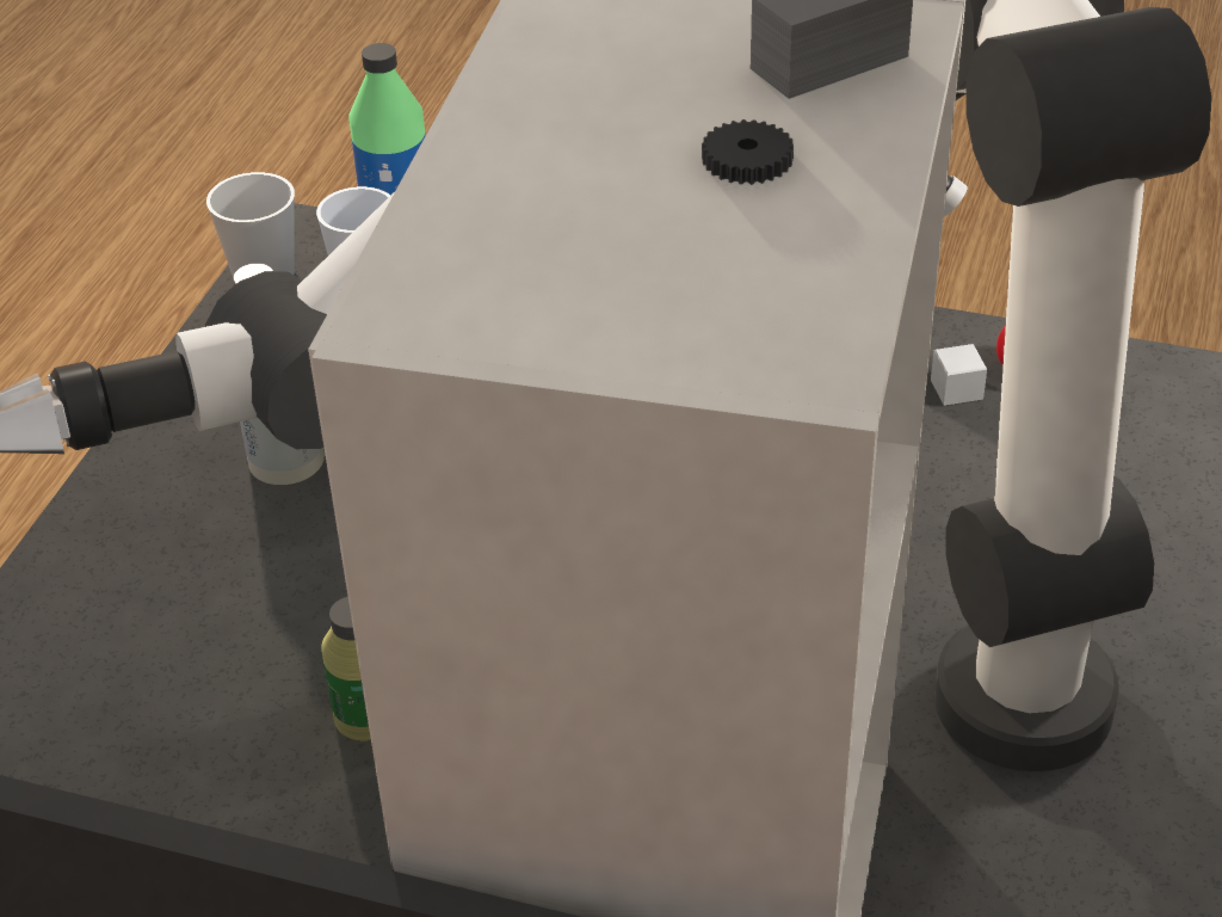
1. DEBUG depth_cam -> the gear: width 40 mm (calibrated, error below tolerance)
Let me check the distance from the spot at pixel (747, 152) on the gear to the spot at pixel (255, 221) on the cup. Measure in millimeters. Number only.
952
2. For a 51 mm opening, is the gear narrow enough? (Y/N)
Y
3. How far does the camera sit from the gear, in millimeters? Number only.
886
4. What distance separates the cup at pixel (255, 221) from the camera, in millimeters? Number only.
1759
